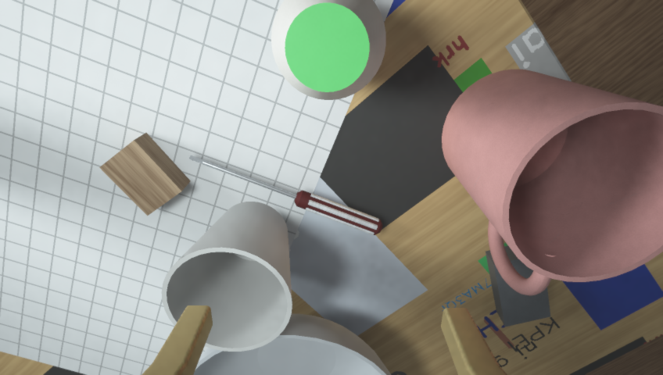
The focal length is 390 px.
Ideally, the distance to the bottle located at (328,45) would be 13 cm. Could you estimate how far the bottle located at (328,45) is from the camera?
~13.9 cm
